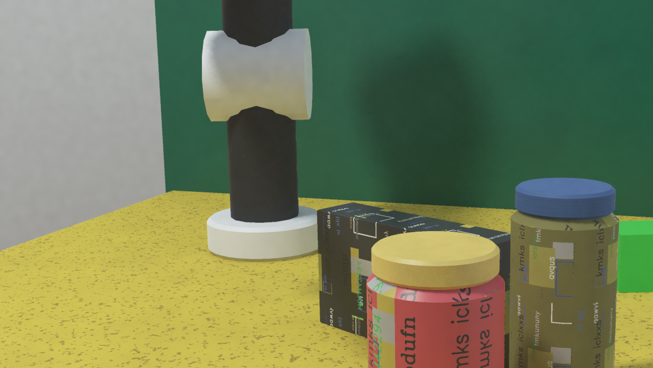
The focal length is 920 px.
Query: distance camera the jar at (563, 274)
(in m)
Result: around 0.527 metres
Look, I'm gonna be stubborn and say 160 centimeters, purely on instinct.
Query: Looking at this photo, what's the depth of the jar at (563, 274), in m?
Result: around 0.527 metres
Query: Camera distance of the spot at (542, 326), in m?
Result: around 0.537 metres
